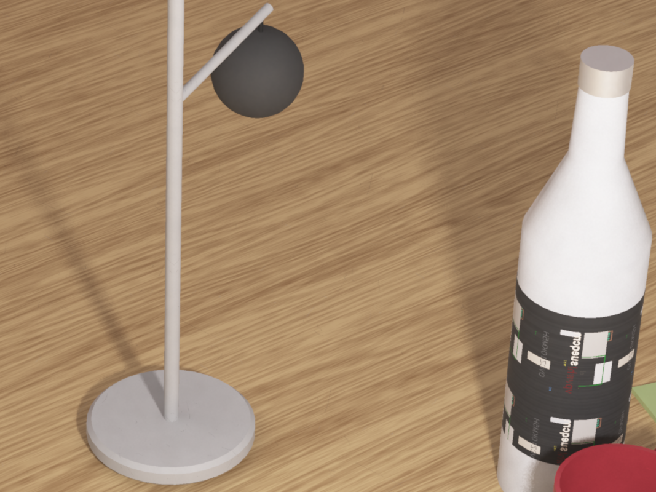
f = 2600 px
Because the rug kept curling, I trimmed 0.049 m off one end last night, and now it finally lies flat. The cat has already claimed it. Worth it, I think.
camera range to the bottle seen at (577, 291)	1.5 m
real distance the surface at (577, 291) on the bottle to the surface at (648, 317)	0.3 m
